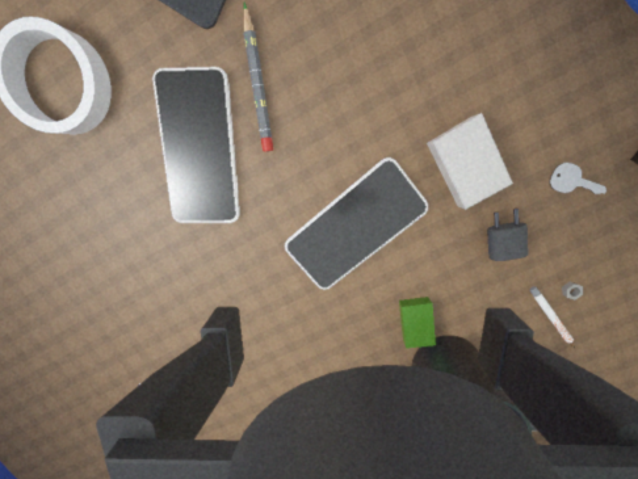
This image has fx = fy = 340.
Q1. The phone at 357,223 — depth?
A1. Depth: 13.7 inches.

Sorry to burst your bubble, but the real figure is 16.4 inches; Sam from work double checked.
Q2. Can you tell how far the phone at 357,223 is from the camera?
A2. 16.4 inches.

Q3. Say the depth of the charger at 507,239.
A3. The depth is 15.5 inches.

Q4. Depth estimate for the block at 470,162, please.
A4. It's 14.7 inches away.

